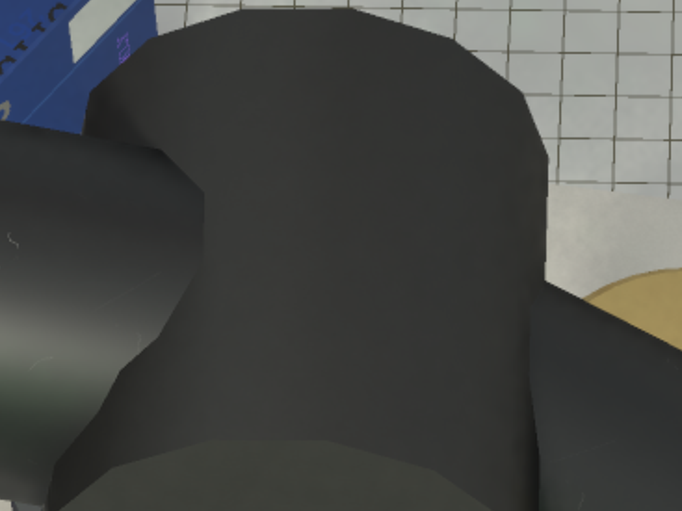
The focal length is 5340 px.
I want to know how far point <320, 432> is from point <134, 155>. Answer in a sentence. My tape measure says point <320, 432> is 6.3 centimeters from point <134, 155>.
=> The answer is 6.3 centimeters.
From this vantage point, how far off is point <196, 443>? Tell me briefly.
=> 79.8 centimeters.
